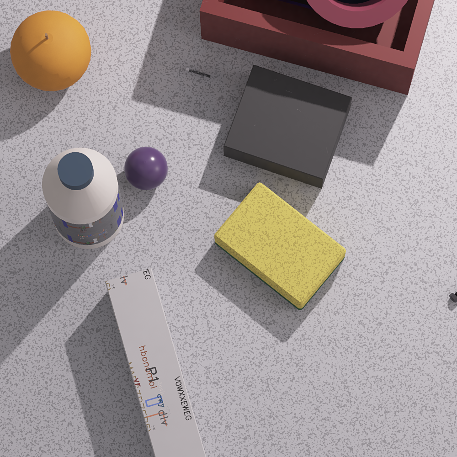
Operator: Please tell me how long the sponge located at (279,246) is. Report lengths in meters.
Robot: 0.1 meters
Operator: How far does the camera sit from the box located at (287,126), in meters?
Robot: 1.85 meters
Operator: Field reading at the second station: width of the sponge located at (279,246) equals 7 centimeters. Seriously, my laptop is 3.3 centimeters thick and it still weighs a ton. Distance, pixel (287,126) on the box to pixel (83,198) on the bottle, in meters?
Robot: 0.22 meters
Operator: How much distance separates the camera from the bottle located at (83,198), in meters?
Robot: 1.78 meters
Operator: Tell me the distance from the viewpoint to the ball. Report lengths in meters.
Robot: 1.88 meters
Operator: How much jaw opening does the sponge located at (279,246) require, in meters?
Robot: 0.07 meters
